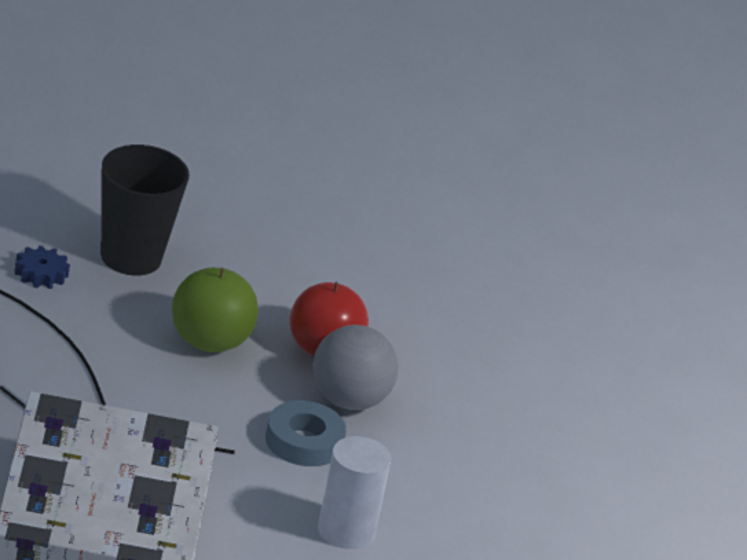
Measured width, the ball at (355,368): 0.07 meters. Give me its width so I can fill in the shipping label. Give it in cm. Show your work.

True size = 7.0 cm (your figure)
Answer: 7.0 cm
